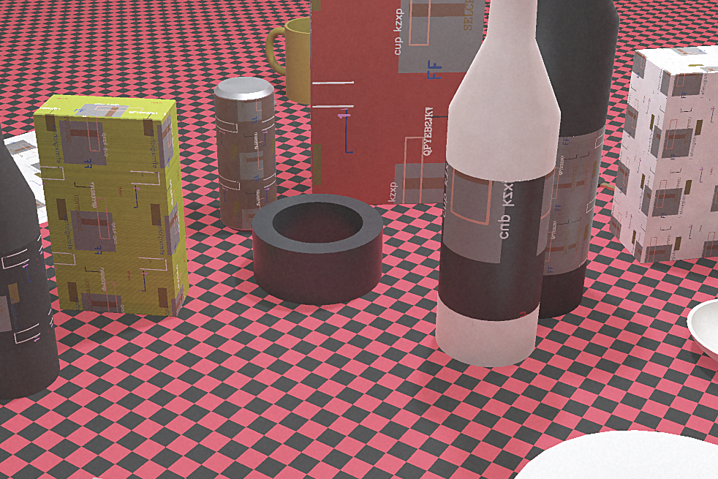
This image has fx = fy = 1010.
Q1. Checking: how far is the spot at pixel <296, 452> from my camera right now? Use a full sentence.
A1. Along the camera's viewing axis, the spot at pixel <296, 452> is 0.66 m out.

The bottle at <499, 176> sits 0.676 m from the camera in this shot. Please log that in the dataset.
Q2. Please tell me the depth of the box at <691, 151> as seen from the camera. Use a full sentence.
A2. The camera sees the box at <691, 151> at a depth of 0.845 m.

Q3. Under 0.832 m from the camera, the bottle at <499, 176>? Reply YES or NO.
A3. YES.

